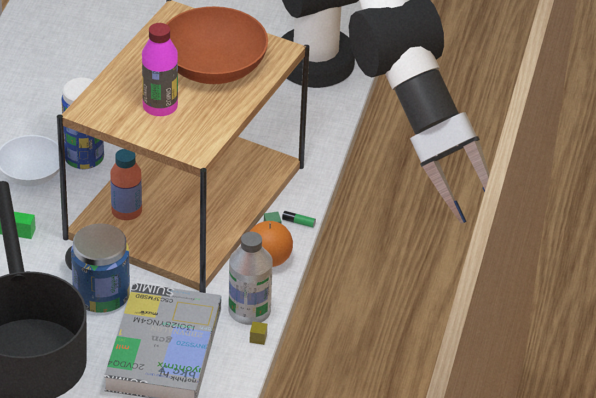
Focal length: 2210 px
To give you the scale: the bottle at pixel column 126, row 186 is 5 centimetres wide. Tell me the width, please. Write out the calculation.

True size: about 5.0 cm (from the question)
There's nothing to calculate: the width is 5.0 cm.
